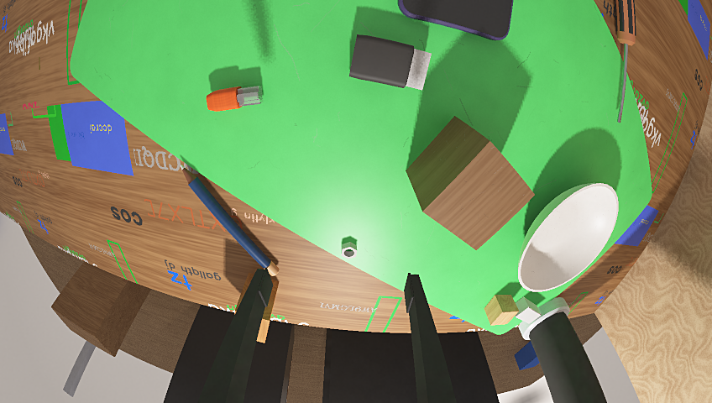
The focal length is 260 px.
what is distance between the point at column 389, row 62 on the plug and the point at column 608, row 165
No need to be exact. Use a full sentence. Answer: The point at column 389, row 62 on the plug and the point at column 608, row 165 are 26 centimeters apart.
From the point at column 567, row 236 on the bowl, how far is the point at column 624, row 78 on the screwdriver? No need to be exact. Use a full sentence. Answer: Taking depth into account, the point at column 567, row 236 on the bowl and the point at column 624, row 78 on the screwdriver are 18 centimeters apart.
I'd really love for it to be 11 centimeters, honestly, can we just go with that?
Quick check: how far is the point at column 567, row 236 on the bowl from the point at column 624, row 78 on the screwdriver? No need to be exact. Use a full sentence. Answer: As the crow flies, the point at column 567, row 236 on the bowl to the point at column 624, row 78 on the screwdriver is 18 centimeters.
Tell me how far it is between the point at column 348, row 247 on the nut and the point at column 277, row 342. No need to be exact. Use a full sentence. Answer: Taking depth into account, the point at column 348, row 247 on the nut and the point at column 277, row 342 are 163 centimeters apart.
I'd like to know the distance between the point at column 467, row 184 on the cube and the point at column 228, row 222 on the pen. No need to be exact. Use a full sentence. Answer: The distance from the point at column 467, row 184 on the cube to the point at column 228, row 222 on the pen is 18 centimeters.
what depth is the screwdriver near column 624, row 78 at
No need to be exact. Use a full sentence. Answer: The distance from the camera to the screwdriver near column 624, row 78 is 13 centimeters.
